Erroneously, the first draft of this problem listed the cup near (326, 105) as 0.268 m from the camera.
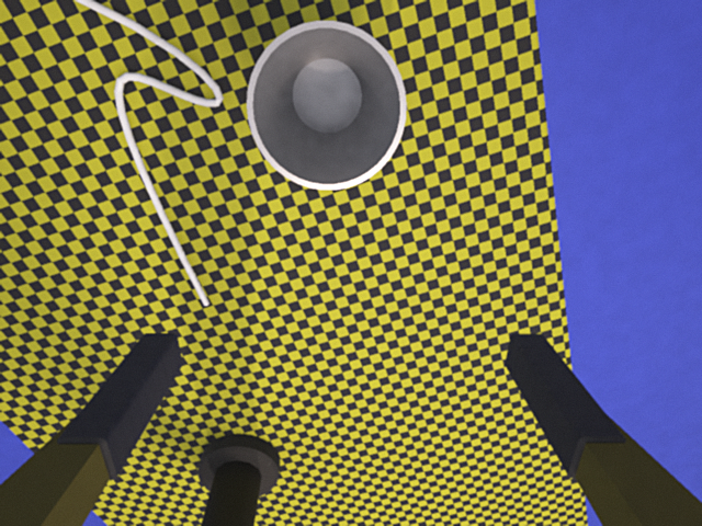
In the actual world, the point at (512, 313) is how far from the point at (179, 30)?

0.369 m

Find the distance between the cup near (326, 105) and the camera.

0.302 m

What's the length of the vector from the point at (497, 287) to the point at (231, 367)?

0.273 m

